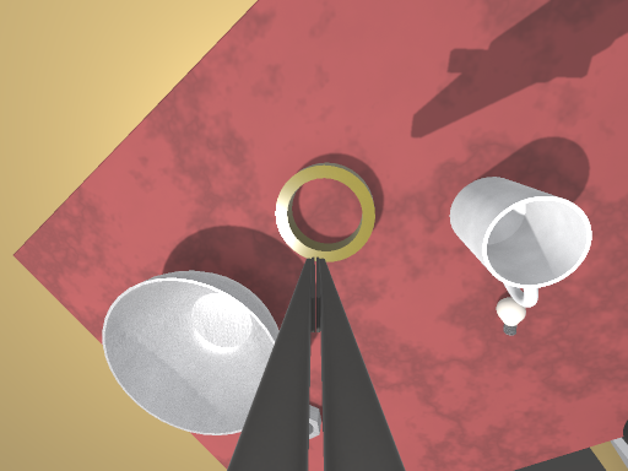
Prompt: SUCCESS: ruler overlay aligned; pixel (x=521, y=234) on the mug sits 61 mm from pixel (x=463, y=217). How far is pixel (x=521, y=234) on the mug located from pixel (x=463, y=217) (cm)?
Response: Based on your figure, 6.1 cm.

